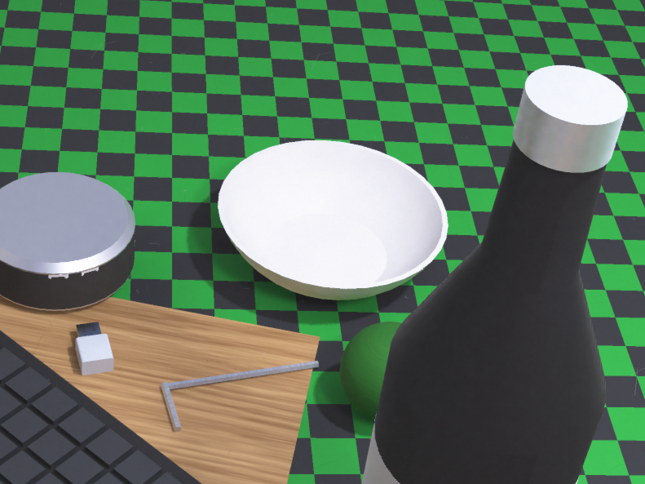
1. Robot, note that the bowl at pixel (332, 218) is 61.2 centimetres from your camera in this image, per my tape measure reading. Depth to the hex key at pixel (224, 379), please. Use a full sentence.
The z-distance from the camera to the hex key at pixel (224, 379) is 52.9 centimetres.
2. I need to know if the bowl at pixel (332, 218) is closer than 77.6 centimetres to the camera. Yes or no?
yes
